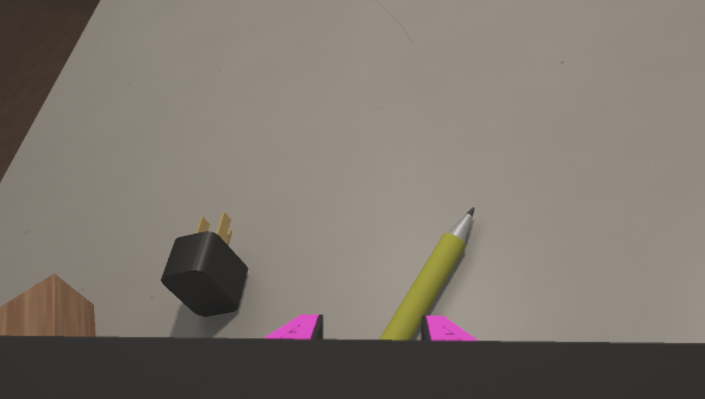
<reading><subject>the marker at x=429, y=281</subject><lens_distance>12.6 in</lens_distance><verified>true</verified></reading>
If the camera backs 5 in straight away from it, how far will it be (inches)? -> That comes to 17.6 in.
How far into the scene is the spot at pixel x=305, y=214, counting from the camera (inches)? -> The depth of the spot at pixel x=305, y=214 is 15.9 in.
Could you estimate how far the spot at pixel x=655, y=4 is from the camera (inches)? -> The range from the camera to the spot at pixel x=655, y=4 is 15.5 in.
